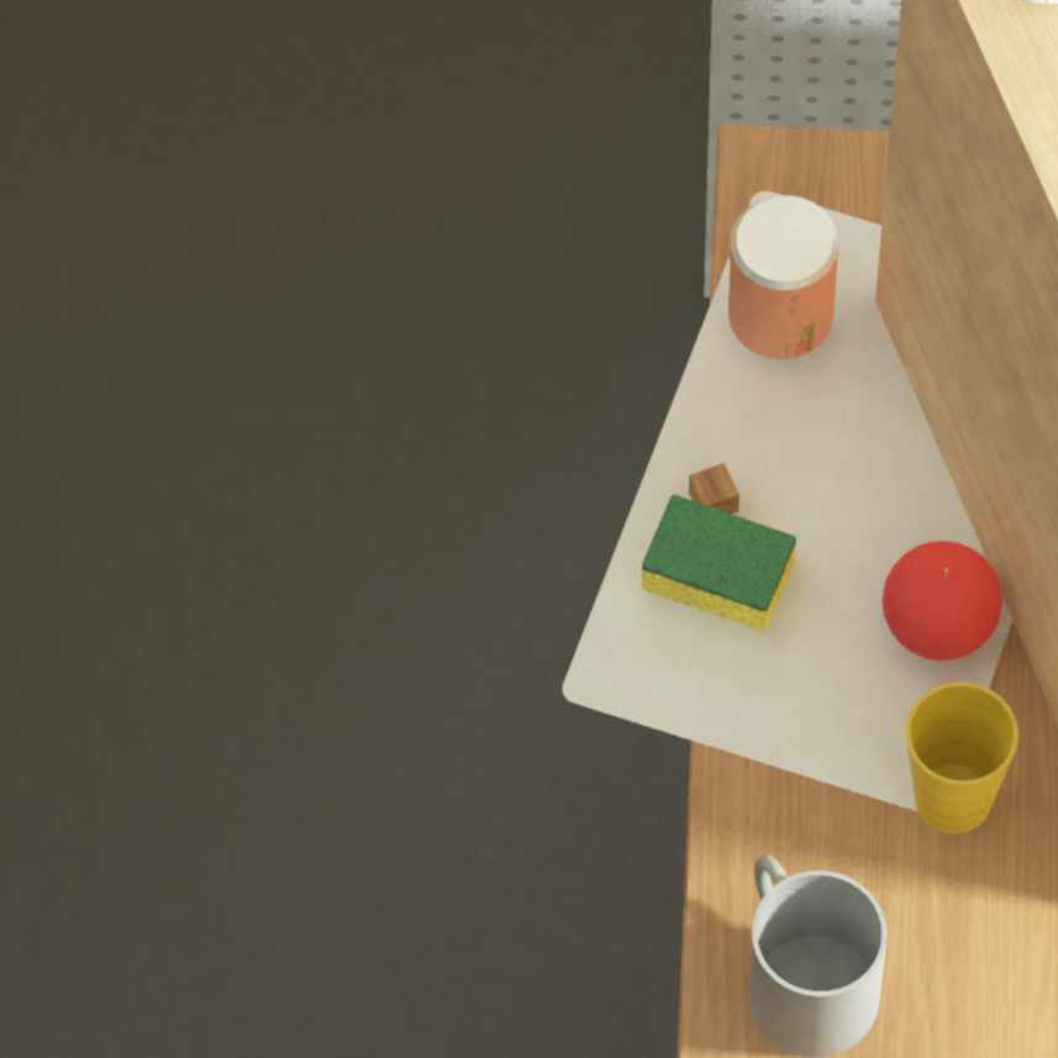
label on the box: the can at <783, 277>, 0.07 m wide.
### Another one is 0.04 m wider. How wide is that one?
That would be 0.11 m.

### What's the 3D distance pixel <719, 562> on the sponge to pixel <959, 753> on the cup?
It comes to 0.2 m.

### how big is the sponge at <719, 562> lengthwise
0.09 m.

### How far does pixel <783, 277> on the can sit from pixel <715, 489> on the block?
0.15 m

